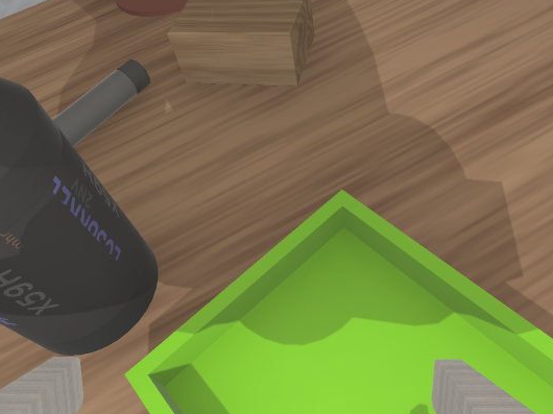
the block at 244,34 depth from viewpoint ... 9.4 in
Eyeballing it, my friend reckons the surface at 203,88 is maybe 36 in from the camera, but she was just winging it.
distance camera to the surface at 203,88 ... 10.8 in
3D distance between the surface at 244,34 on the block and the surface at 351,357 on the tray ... 6.8 in
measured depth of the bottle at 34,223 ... 5 in
